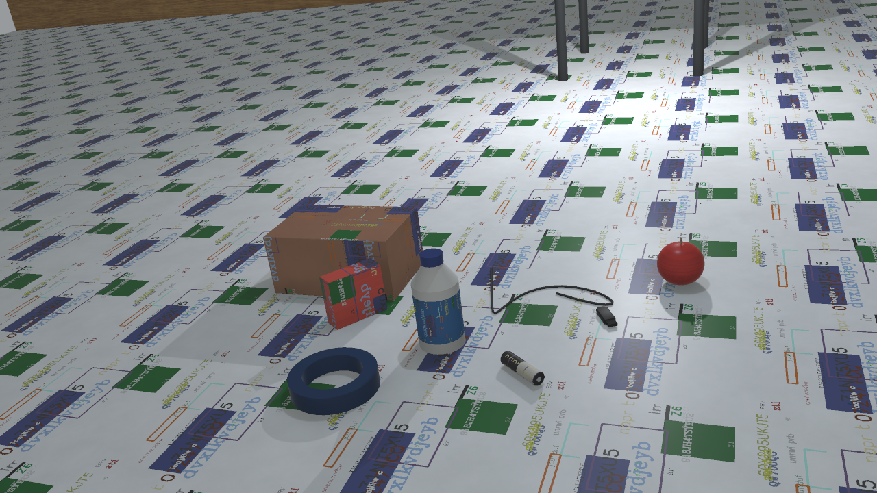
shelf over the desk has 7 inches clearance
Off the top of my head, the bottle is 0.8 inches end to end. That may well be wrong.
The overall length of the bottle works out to 5.5 inches.
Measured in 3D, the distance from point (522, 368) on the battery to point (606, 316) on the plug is 6.7 inches.
